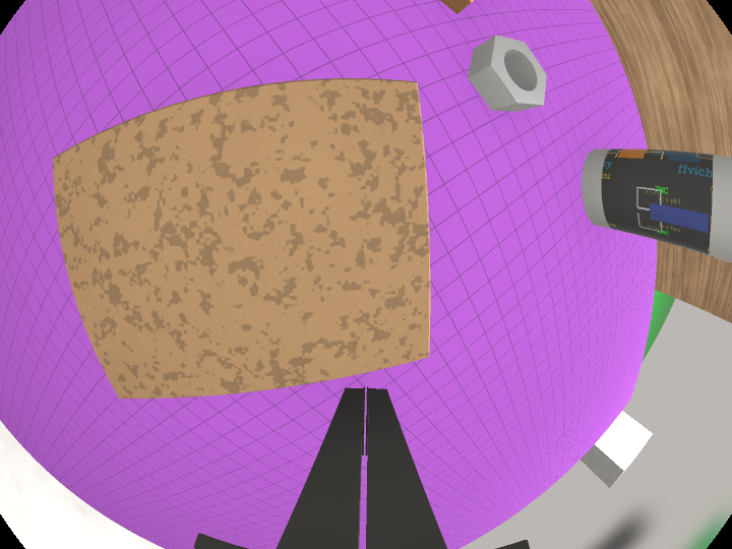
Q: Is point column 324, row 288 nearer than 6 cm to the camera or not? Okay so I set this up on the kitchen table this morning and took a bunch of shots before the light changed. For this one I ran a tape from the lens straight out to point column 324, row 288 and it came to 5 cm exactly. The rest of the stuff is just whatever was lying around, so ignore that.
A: yes
